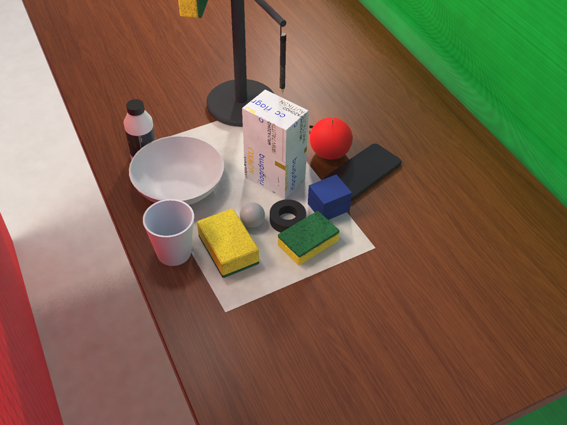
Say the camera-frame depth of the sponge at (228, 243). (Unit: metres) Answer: 1.114 metres
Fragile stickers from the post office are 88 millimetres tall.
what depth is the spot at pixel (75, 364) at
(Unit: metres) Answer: 2.048 metres
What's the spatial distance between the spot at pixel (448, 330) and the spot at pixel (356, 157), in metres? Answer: 0.387 metres
